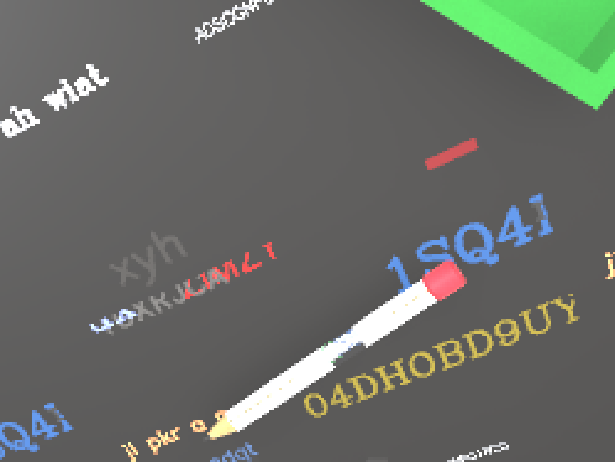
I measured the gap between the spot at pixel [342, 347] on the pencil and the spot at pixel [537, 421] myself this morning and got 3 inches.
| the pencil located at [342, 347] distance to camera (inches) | 8.4 |
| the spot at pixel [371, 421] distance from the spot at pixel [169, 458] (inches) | 2.8 |
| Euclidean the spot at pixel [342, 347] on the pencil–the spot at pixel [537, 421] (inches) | 3 |
